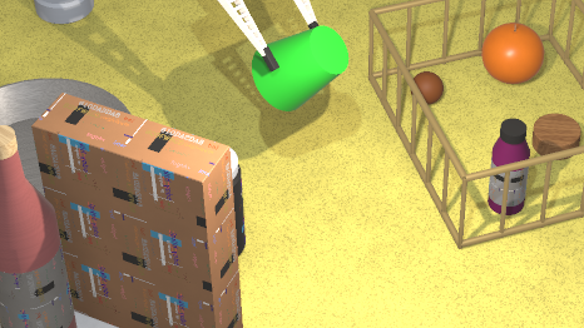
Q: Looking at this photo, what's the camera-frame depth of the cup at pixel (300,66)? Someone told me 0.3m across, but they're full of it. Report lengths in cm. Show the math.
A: Real size: about 6.7 cm
Edge pixels: (280, 40), (319, 89)
Apparent size = sqrt((319 - 280)^2 + (89 - 40)^2) = 63 px
Focal length: about 1430 px
Distance from the camera = focal length * real size / apparent size = 1430 * 6.7 / 63 = 152.1 cm
